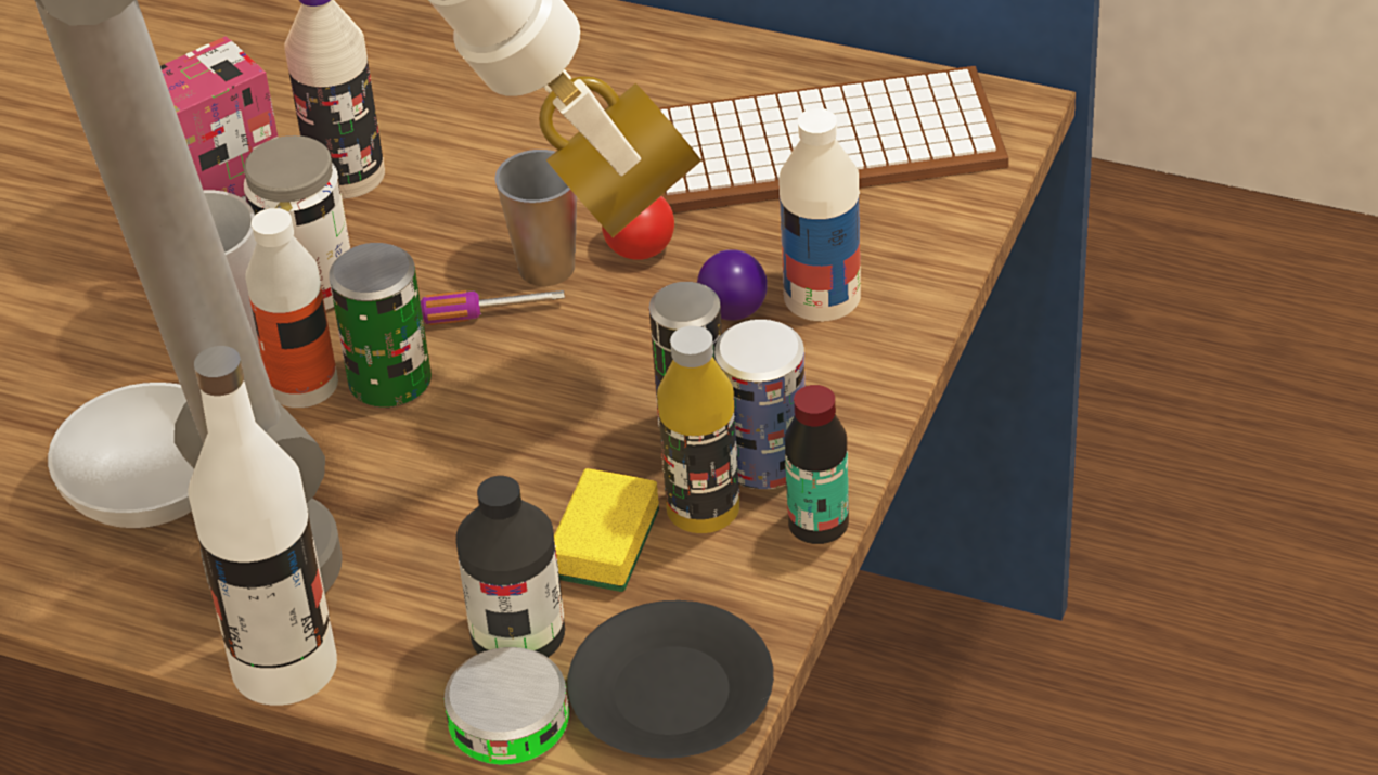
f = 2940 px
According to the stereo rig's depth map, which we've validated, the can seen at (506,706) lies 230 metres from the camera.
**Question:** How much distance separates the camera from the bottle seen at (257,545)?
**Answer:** Approx. 1.98 metres.

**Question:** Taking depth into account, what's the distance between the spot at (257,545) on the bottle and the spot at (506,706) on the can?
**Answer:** Approx. 0.21 metres.

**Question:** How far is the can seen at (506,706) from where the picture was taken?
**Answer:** It looks closer to 2.04 metres, so I'd double-check that 230 metres.

